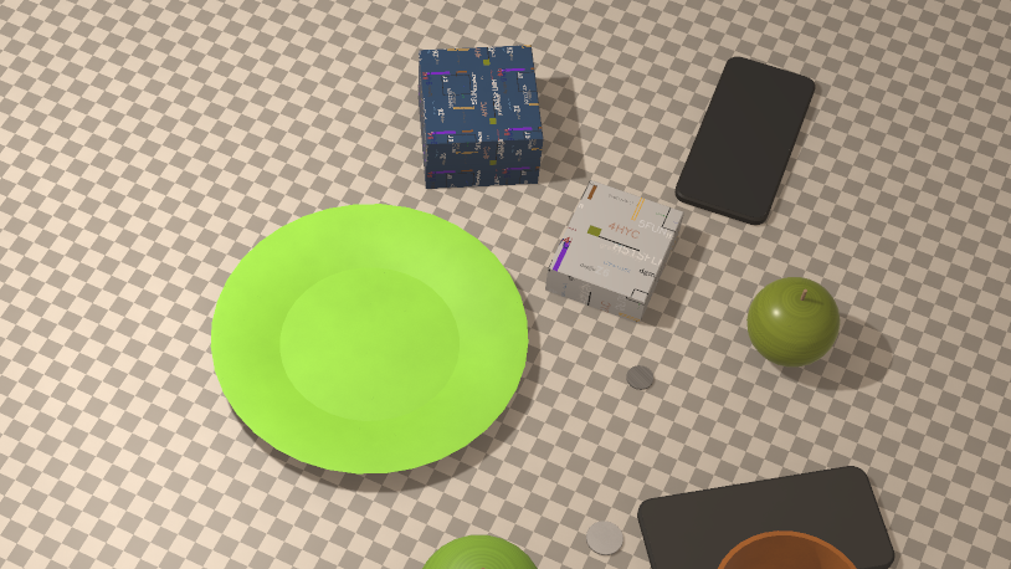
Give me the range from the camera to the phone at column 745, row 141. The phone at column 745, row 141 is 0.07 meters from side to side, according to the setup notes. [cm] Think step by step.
Real span = 7.0 cm (as stated)
Edges: (702, 123), (789, 156)
Span in pixels = √((789 - 702)² + (156 - 123)²) = 93 px
Focal length ≈ 1660 px
Depth = focal length · real span / span in pixels = 1660 · 7.0 / 93 = 124.9 cm
